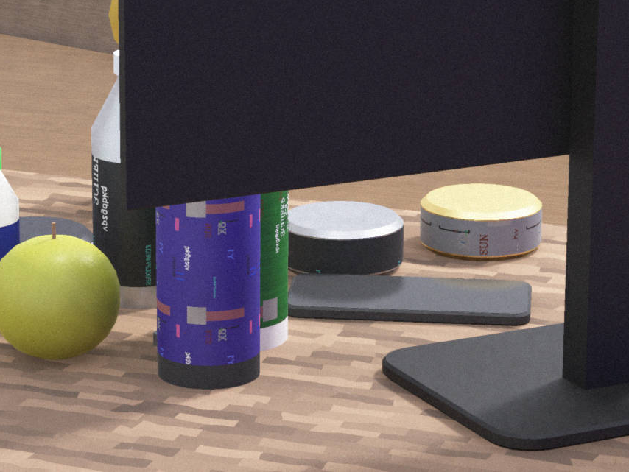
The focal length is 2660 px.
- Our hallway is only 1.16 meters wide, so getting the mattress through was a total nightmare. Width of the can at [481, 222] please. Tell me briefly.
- Somewhere near 0.08 meters.
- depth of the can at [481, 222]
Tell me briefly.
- About 1.84 meters from the camera.
